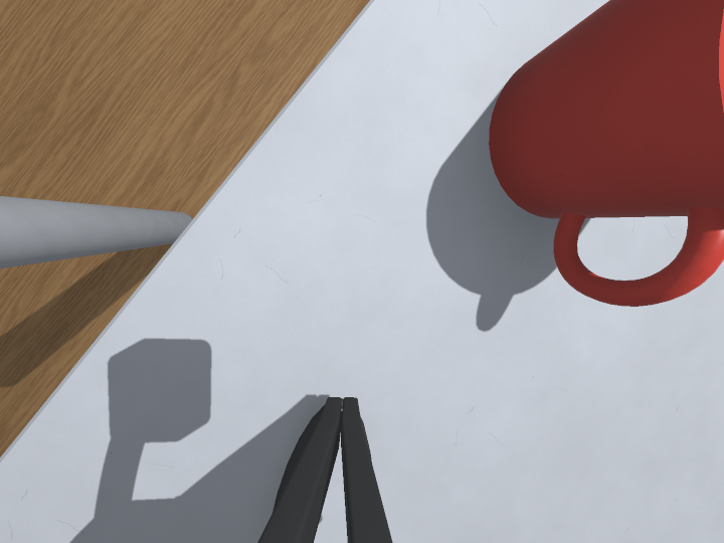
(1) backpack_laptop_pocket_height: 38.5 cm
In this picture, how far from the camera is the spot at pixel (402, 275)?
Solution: 16.5 cm.
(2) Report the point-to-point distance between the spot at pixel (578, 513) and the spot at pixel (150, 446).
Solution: 27 cm.
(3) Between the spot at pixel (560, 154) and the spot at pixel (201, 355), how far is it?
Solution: 18.2 cm.
